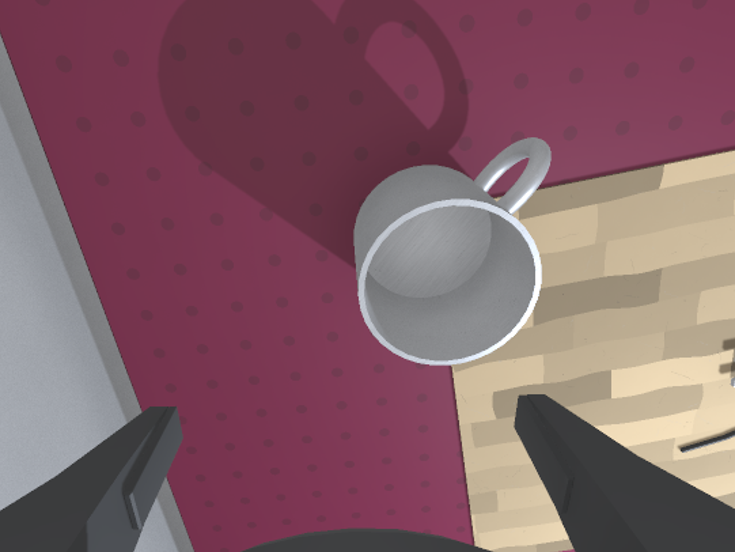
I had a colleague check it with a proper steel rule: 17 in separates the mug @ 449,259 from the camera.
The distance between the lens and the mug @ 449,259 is 17 in.
